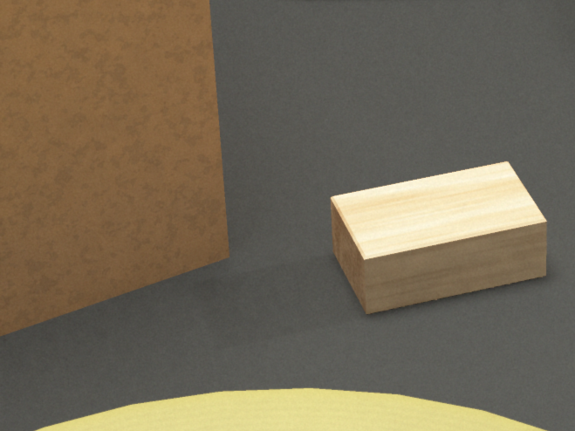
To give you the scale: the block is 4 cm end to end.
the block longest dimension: 4 cm
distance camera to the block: 48.6 cm
